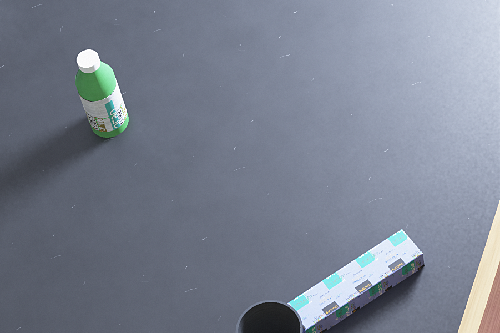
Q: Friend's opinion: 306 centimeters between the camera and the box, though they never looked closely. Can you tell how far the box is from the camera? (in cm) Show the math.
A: Actual span ~ 18.0 cm
Endpoints: (301, 320), (415, 245)
Apparent span = sqrt((415 - 301)**2 + (320 - 245)**2) = 136 px
Focal length ~ 1890 px
Depth = focal length * actual span / apparent span = 1890 * 18.0 / 136 = 250.1 cm
